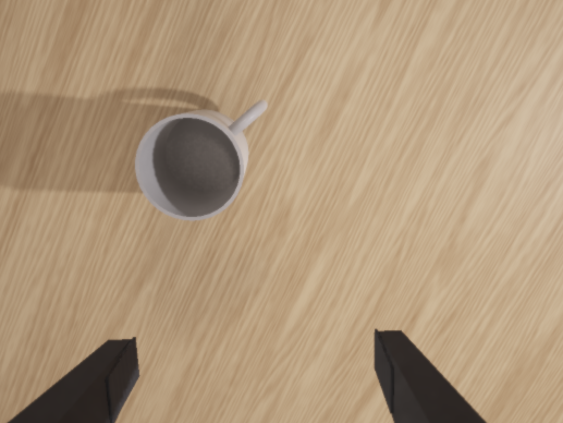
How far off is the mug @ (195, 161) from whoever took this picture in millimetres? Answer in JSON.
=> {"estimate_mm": 471}
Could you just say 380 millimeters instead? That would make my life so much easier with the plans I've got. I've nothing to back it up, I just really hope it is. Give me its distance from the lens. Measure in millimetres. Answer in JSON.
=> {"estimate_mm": 471}
